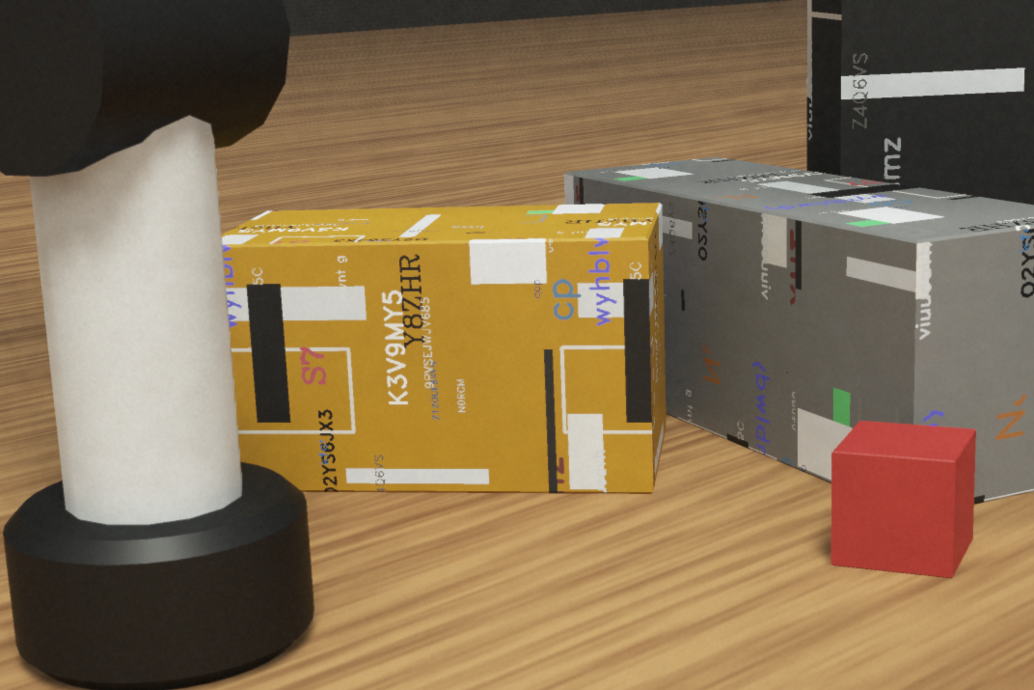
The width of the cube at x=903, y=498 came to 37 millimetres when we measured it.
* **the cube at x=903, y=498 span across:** 37 millimetres
